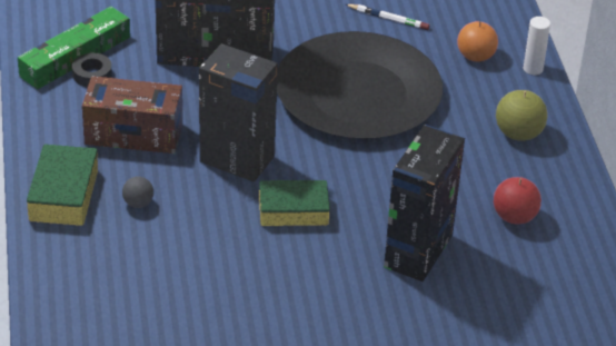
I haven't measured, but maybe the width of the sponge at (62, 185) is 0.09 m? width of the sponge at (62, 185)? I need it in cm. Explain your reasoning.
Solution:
Depth ≈ 231.5 cm
Edge pixels: (33, 182), (92, 187)
Apparent span = √((92 - 33)² + (187 - 182)²) = 59 px
Focal length ≈ 1720 px
True span = depth · apparent span / focal length = 231.5 · 59 / 1720 = 7.9 cm
